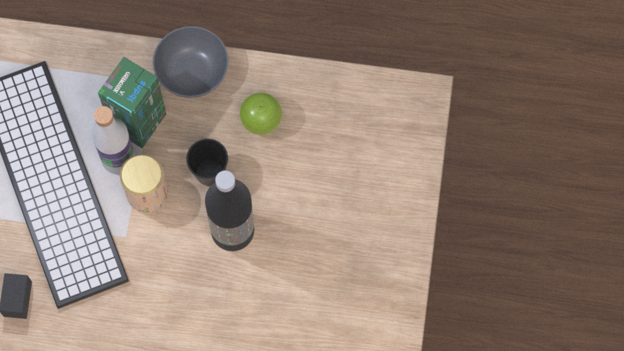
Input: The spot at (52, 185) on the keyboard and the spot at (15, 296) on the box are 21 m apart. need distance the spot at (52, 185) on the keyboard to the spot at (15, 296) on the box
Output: Roughly 21 cm. The 21 m figure must have the wrong number or unit.
